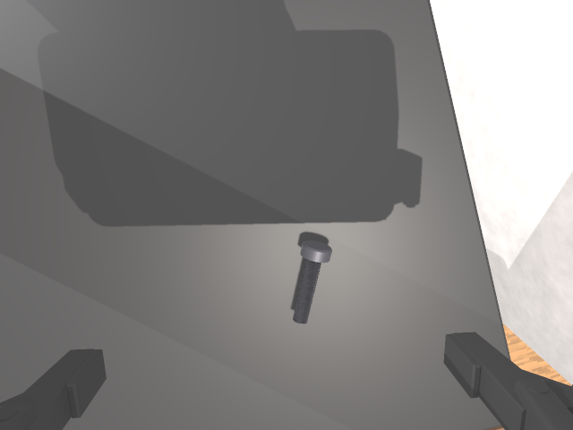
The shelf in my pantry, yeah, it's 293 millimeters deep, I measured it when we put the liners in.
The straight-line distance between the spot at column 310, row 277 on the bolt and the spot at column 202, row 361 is 80 millimeters.
